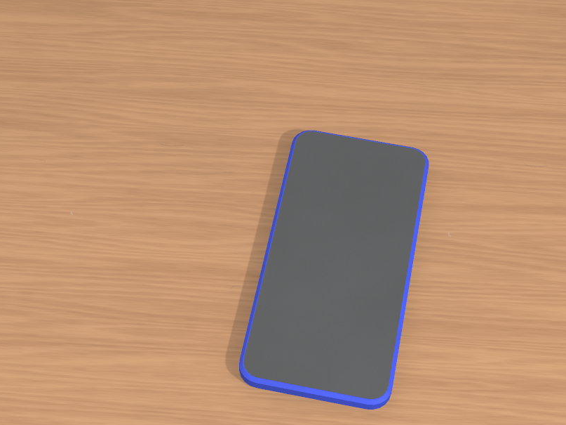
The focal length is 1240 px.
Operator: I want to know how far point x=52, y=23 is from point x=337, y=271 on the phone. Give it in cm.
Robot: 21.8
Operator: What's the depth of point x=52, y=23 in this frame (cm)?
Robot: 67.1
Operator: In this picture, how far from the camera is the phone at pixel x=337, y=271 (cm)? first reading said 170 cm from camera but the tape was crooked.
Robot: 58
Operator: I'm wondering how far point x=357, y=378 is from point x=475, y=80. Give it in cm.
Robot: 19.1
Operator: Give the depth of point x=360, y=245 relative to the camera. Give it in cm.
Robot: 58.8
